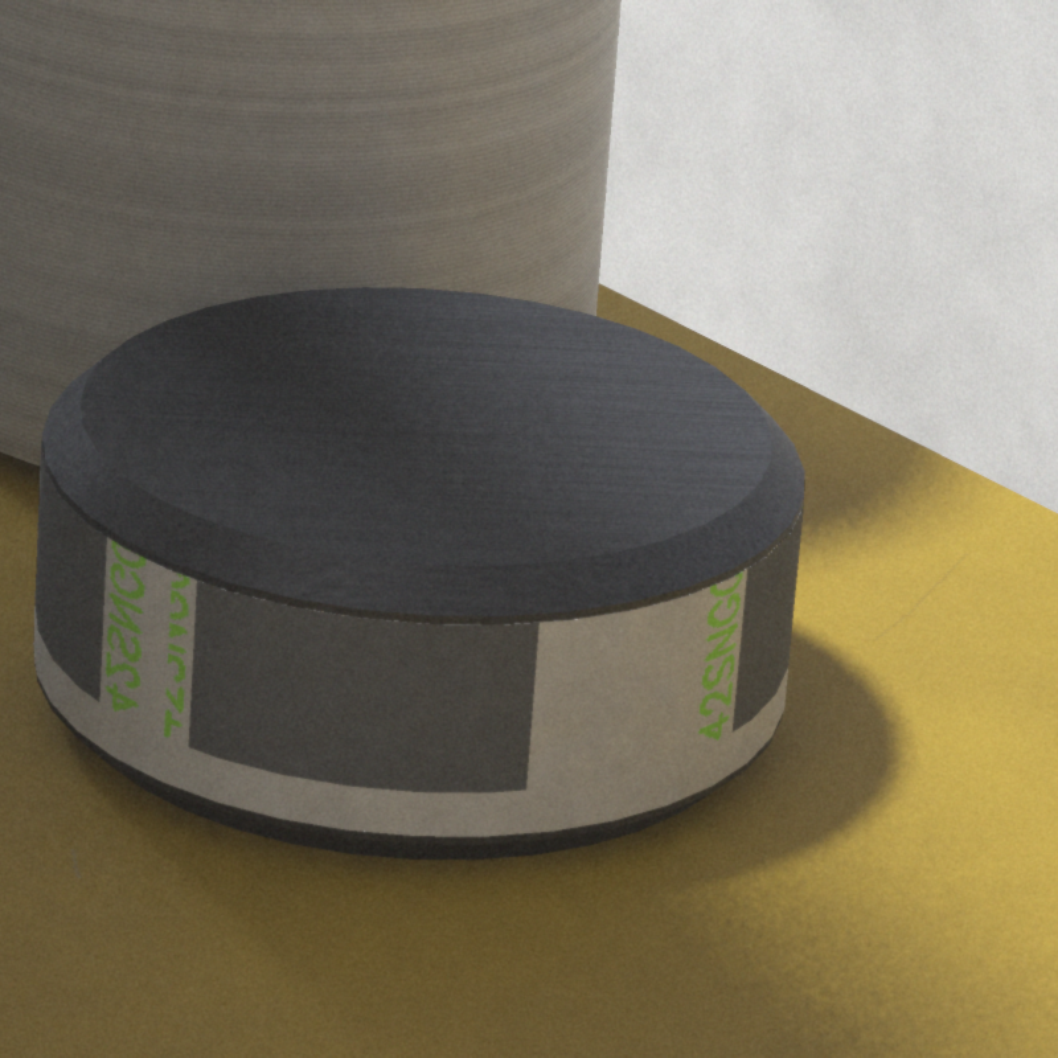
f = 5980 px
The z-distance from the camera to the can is 628 millimeters.
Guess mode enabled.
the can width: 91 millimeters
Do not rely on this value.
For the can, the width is 83 millimeters.
